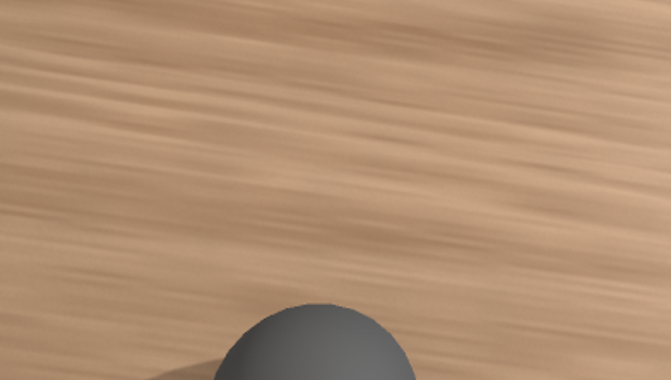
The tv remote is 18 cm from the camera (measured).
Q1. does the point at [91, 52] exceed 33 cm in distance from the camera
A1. No.

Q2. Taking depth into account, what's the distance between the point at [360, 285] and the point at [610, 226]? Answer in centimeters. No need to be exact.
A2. ~7 cm.

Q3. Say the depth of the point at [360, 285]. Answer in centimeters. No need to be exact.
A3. ~18 cm.

